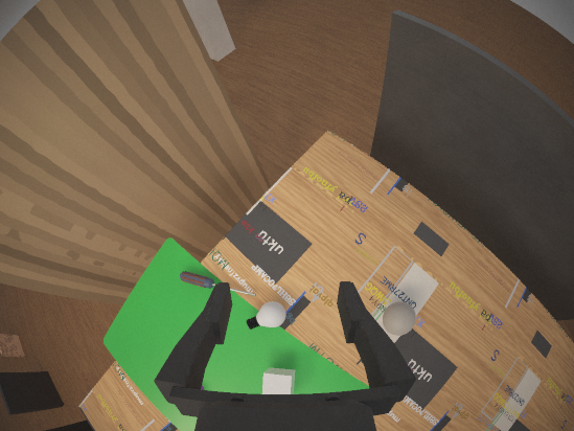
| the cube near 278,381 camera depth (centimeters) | 25.1 |
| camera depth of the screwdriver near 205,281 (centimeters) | 32.4 |
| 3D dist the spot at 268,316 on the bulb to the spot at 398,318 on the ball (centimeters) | 14.5 |
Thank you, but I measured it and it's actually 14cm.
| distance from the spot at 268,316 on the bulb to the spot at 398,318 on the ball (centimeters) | 14 |
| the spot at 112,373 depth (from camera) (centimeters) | 29.4 |
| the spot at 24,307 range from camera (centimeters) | 115.3 |
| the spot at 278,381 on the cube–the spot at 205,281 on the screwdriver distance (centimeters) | 15 |
